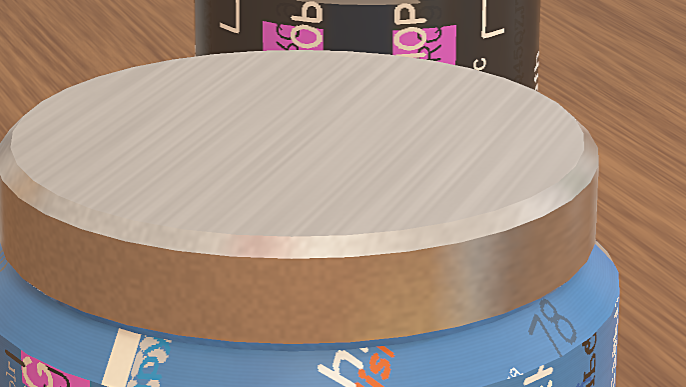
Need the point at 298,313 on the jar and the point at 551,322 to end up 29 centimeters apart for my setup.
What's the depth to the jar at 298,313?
About 28 centimeters.
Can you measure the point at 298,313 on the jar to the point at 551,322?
About 4 centimeters.
